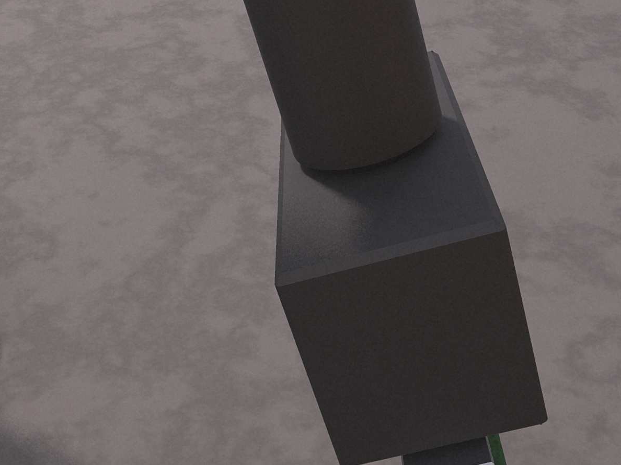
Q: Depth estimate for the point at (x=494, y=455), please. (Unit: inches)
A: 11.1 inches.
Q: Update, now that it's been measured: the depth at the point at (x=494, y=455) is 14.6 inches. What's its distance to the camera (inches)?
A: 14.6 inches.
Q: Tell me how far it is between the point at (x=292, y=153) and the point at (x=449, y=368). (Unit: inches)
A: 3.8 inches.
